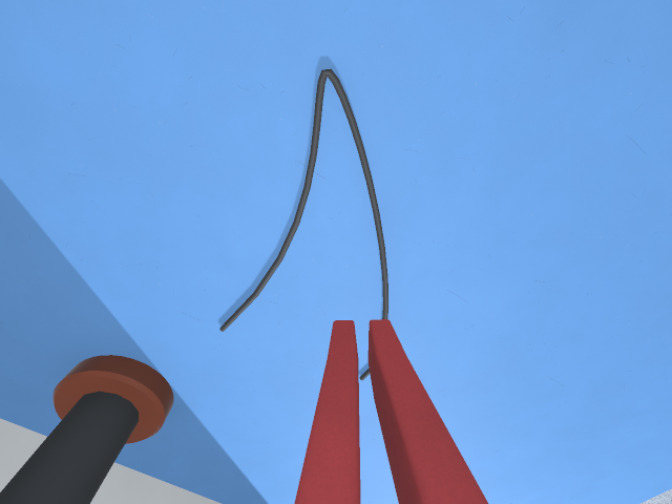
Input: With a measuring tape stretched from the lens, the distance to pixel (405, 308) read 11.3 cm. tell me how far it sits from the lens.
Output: 11.3 cm
